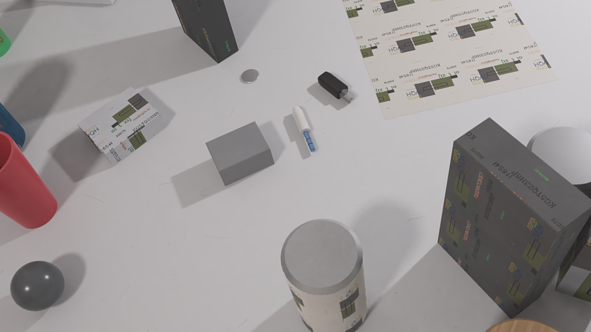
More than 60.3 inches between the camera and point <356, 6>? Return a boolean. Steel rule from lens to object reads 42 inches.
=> false
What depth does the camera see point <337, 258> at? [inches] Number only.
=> 23.6
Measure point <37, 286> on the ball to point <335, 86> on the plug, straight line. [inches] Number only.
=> 21.3
